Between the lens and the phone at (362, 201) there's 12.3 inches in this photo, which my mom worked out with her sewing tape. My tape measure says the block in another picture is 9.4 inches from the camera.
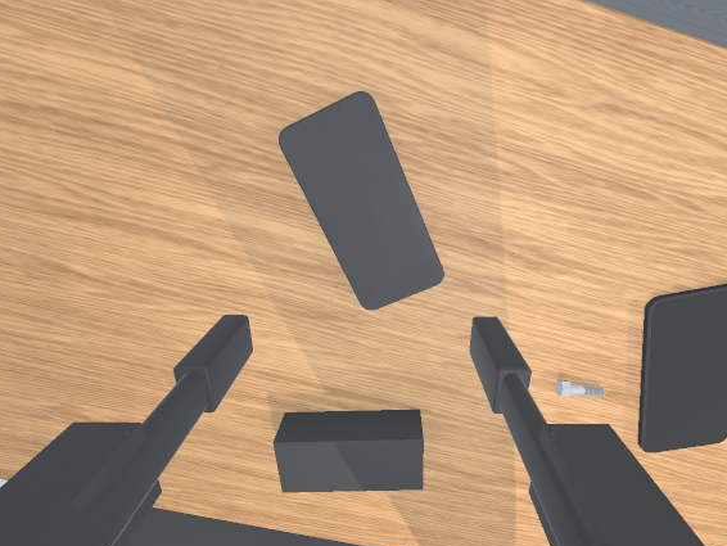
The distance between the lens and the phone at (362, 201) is 12.3 inches.
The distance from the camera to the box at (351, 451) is 14.1 inches.
